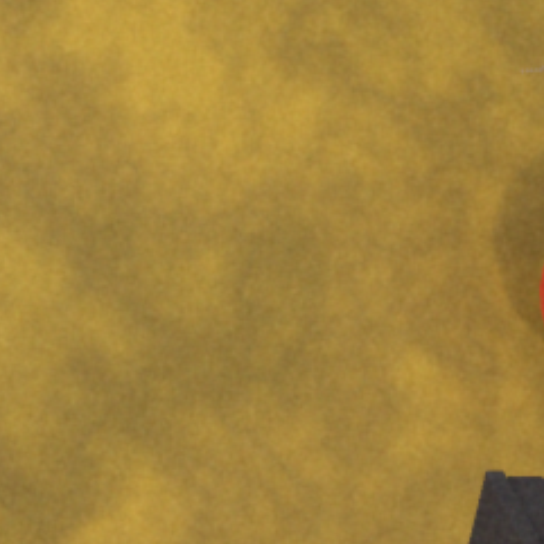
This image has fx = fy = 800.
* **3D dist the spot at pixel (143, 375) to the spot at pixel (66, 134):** 2.2 in
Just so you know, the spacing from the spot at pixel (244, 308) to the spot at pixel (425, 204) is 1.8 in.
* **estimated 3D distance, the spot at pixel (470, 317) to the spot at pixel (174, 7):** 3.7 in
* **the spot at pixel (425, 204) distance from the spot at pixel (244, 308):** 1.8 in
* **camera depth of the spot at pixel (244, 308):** 6.8 in
